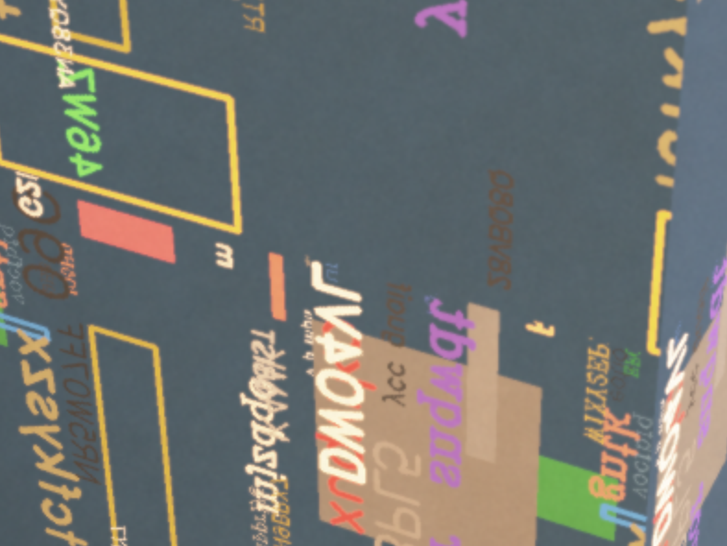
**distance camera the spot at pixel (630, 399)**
8.1 inches

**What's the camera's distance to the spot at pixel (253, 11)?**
7.9 inches

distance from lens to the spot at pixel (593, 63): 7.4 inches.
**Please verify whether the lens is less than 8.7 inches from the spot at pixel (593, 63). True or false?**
true

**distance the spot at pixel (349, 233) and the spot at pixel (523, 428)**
1 inch

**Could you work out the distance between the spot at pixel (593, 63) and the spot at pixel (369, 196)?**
1.2 inches

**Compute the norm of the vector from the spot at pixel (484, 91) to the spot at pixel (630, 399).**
1.4 inches

